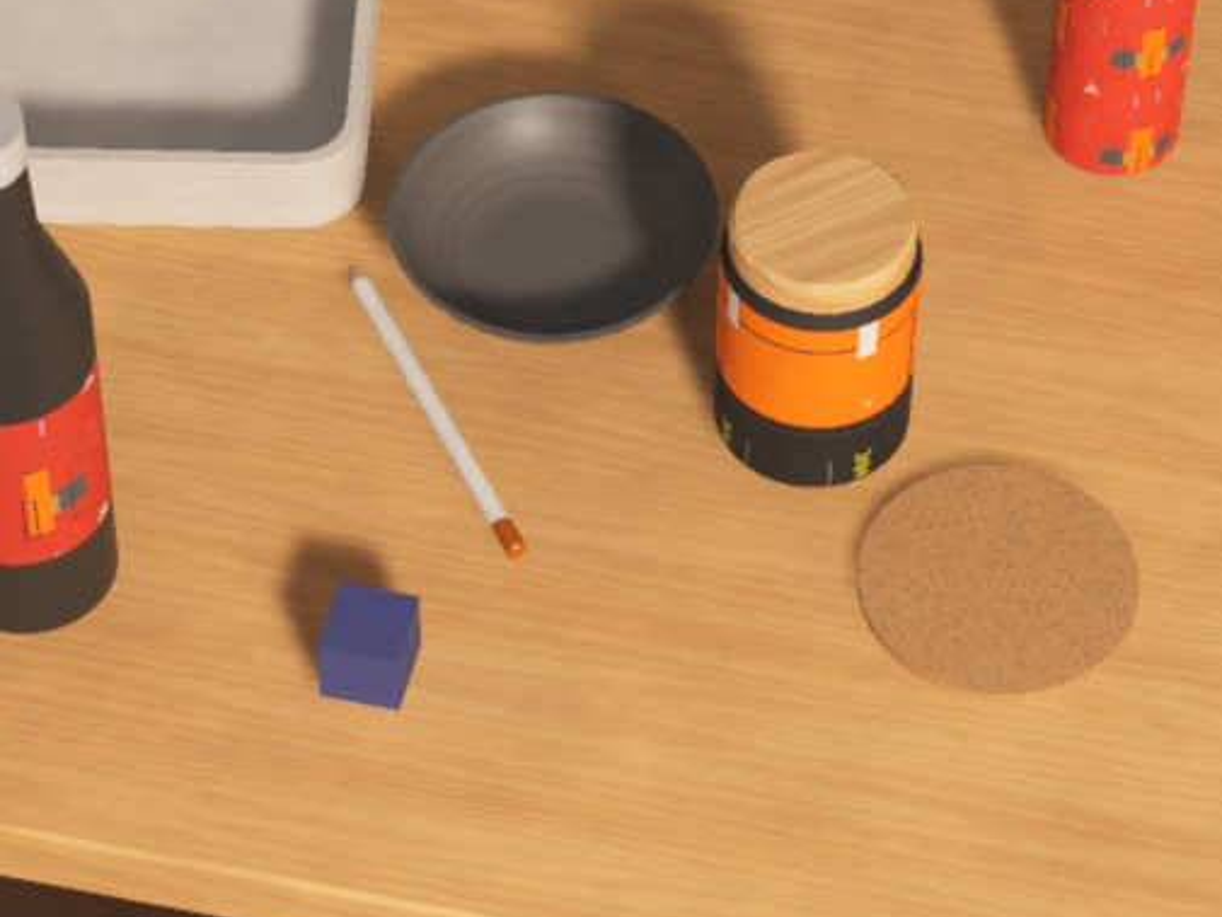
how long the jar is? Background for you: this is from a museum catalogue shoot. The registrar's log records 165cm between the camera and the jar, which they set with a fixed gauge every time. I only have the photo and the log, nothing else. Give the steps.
Distance from the camera = 165.0 cm (given)
Edge pixels: (811, 487), (825, 151)
Size in pixels = √((825 − 811)² + (487 − 151)²) = 336 px
Focal length ≈ 4650 px
Actual size = distance from the camera × size in pixels ÷ focal length = 165.0 × 336 ÷ 4650 = 11.9 cm
